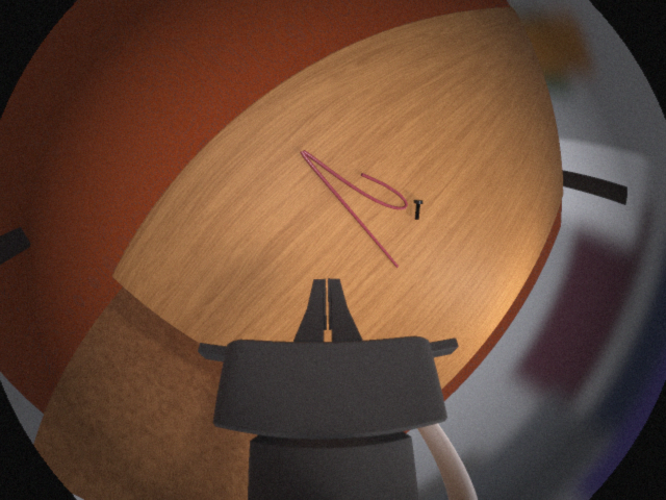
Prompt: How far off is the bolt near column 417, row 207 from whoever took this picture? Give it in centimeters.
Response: 33.3 centimeters

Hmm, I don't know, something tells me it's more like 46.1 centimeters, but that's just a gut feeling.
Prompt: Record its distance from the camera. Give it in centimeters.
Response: 33.3 centimeters

